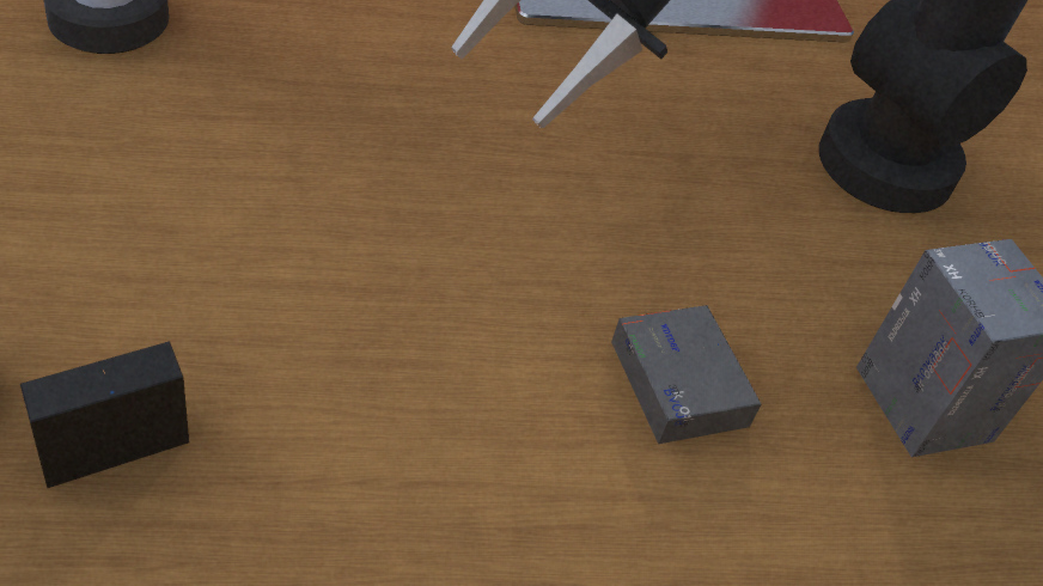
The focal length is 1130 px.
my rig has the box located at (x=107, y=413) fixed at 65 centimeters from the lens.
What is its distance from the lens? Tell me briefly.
The box located at (x=107, y=413) sits 65 centimeters from the camera.
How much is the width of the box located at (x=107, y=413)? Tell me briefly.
The box located at (x=107, y=413) measures 8.6 centimeters across.
